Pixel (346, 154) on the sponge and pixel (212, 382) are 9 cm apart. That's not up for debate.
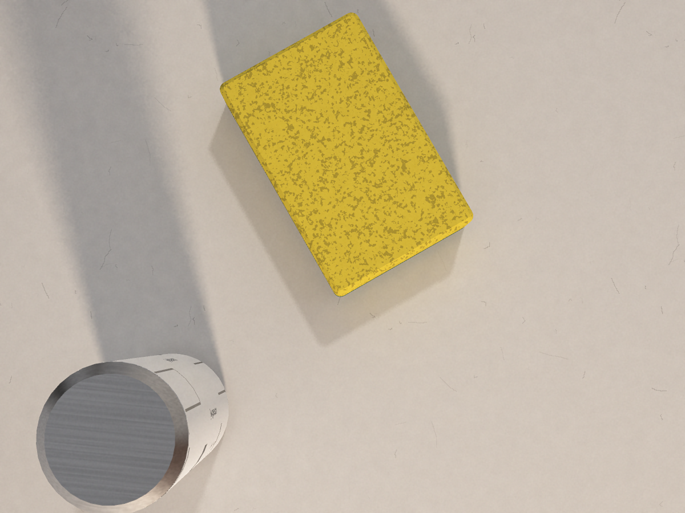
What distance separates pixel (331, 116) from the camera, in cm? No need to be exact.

35

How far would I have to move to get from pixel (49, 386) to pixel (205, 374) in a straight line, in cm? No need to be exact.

7

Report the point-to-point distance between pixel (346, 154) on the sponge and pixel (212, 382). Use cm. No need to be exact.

9

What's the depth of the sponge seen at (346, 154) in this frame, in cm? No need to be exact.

35

